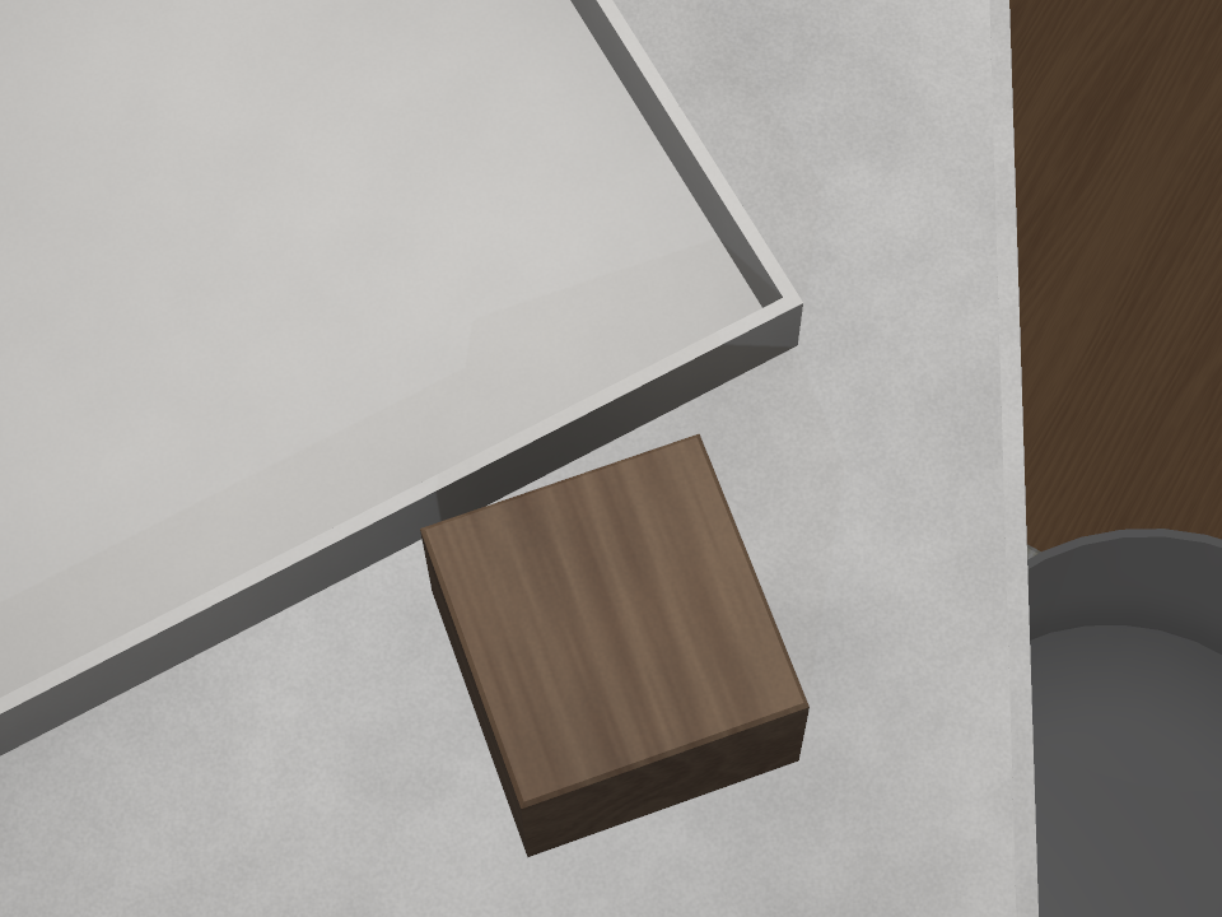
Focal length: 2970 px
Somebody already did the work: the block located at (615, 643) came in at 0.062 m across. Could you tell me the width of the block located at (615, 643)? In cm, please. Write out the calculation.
True size ≈ 6.2 cm (as stated)
So the width is 6.2 cm.
